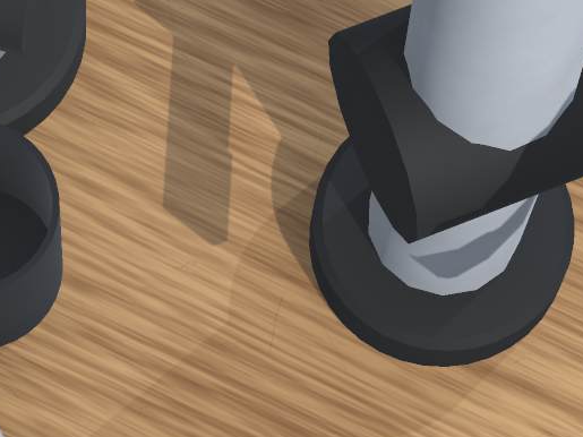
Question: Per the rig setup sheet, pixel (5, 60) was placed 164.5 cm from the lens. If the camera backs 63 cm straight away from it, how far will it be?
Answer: 227.5 cm

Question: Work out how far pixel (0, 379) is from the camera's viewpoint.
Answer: Roughly 163.7 cm

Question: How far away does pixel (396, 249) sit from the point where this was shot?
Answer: Roughly 158.8 cm

